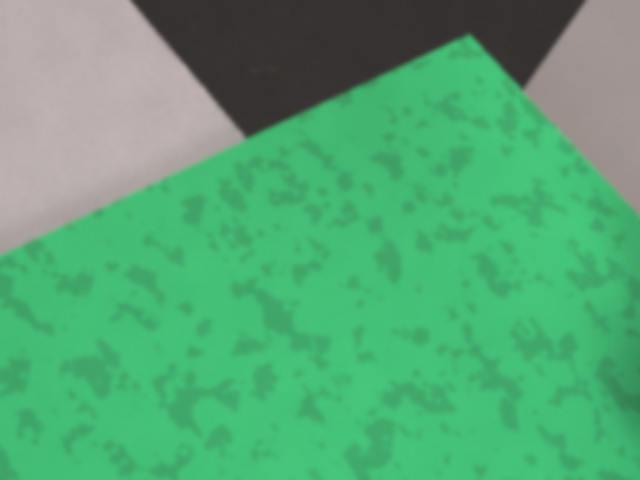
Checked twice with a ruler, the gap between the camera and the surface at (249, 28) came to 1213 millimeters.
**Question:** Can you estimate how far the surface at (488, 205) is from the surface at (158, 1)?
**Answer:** 1106 millimeters

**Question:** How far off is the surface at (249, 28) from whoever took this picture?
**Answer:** 1213 millimeters

